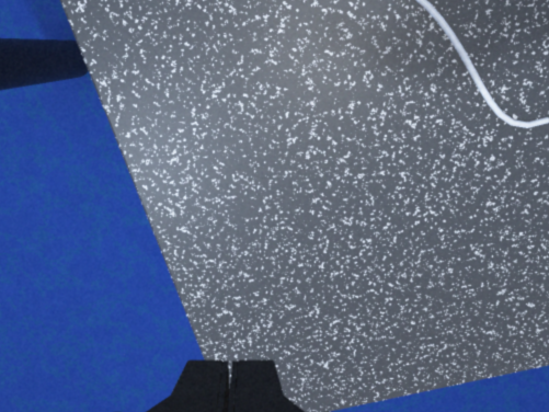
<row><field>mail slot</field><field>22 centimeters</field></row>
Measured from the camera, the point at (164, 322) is 136 centimeters away.
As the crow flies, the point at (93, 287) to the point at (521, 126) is 126 centimeters.
